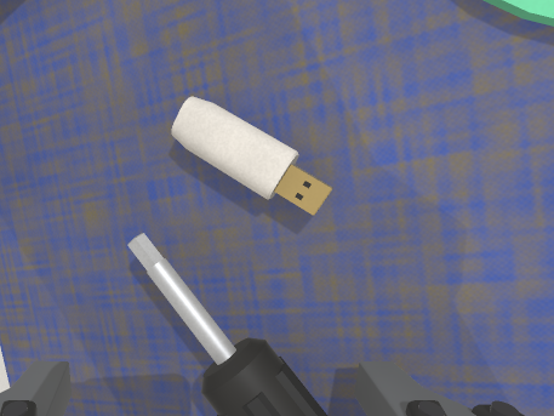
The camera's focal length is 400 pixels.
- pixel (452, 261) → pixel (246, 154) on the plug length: 5.7 centimetres
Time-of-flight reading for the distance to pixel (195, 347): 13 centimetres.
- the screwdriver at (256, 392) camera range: 10.3 centimetres
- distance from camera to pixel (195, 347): 13 centimetres
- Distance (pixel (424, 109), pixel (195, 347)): 9.5 centimetres
